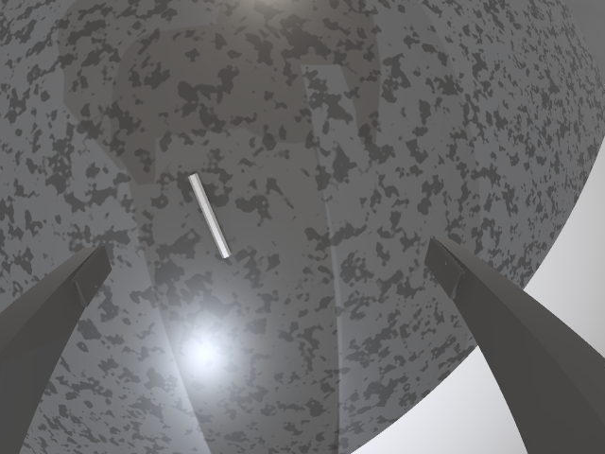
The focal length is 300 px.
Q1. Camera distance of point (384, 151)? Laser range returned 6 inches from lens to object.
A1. 6 inches

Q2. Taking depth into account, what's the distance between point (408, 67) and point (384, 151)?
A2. about 2 inches

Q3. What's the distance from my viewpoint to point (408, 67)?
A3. about 6 inches

